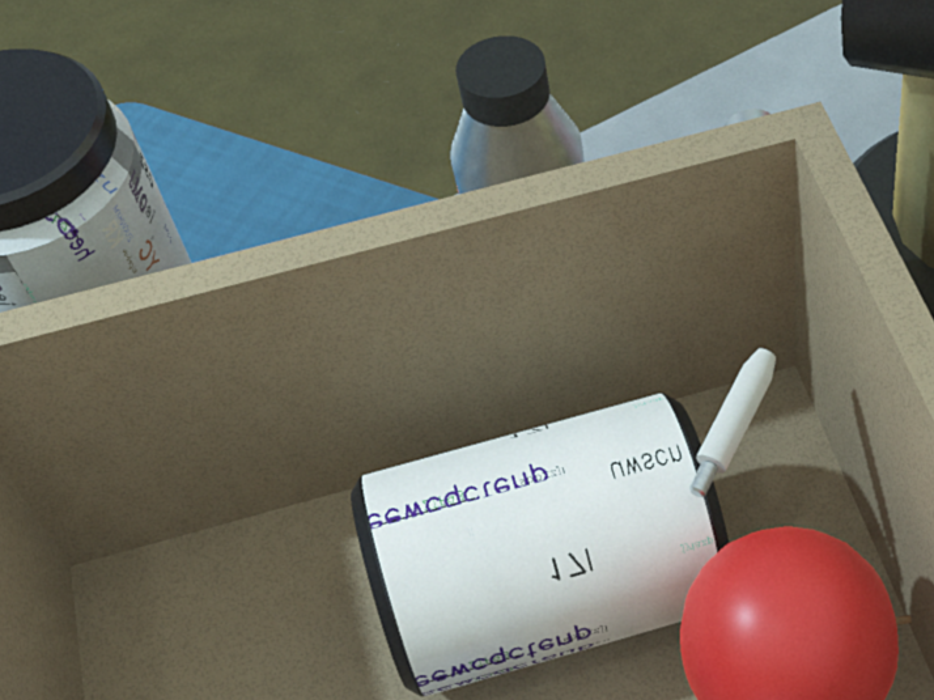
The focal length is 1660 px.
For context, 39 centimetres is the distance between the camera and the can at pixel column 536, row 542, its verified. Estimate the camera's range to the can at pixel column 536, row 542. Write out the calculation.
Distance = 39.0 cm (as stated)
No estimate is needed, so the answer is 39.0 cm.
